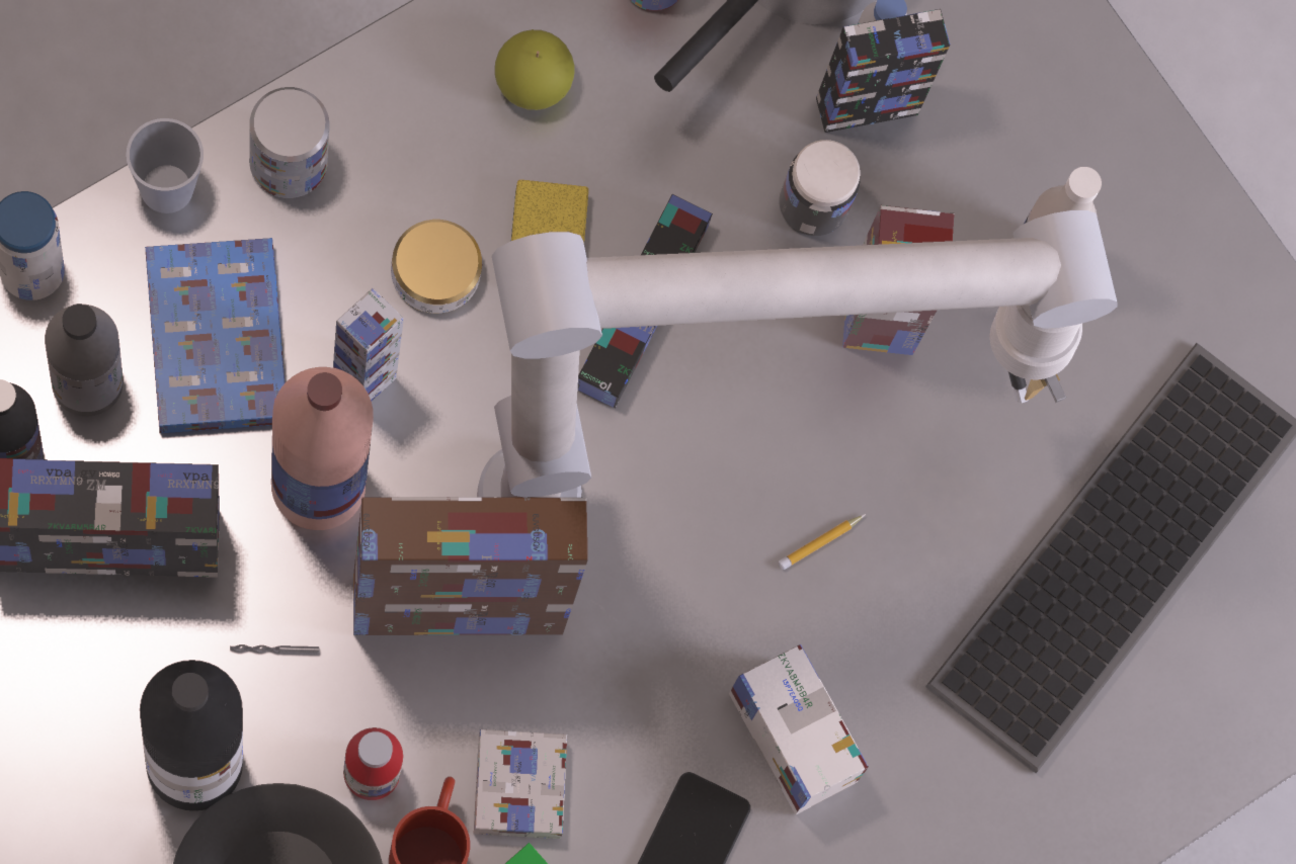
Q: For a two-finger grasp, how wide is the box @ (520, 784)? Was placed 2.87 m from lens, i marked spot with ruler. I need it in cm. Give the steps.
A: Depth ≈ 287.0 cm, as given
Edges: (476, 781), (564, 786)
Size in pixels = sqrt((564 - 476)^2 + (786 - 781)^2) = 88 px
Focal length ≈ 3990 px
Physical size = depth * size in pixels / focal length = 287.0 * 88 / 3990 = 6.3 cm
